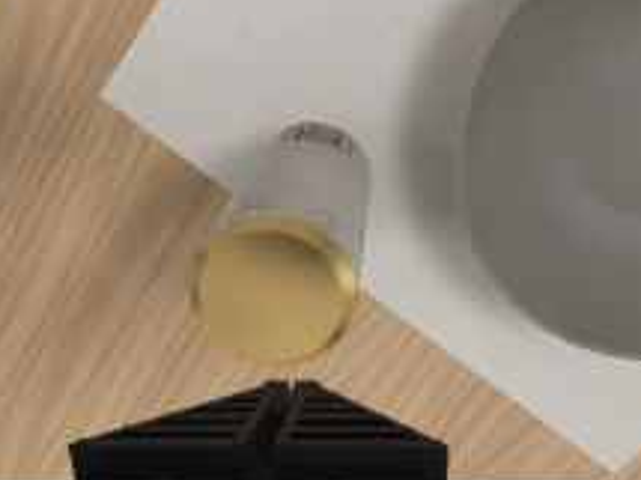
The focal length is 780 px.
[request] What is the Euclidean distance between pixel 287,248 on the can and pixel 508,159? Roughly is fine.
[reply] 6 inches
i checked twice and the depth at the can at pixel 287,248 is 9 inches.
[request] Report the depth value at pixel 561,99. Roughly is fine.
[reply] 13 inches
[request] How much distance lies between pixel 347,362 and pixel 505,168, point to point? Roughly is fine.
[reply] 5 inches
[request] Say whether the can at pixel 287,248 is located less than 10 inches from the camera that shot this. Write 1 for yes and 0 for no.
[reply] 1
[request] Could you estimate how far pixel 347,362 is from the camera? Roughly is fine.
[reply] 15 inches
